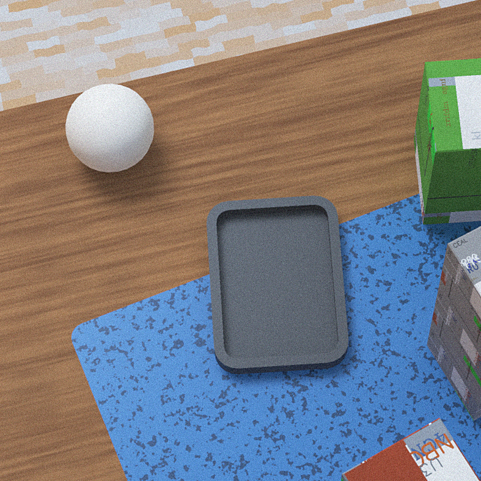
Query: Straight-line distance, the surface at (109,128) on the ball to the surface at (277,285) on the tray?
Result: Straight line: 0.15 metres.
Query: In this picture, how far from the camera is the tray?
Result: I'd estimate 1.31 metres.
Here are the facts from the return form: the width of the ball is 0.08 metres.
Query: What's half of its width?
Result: That would be 0.04 metres.
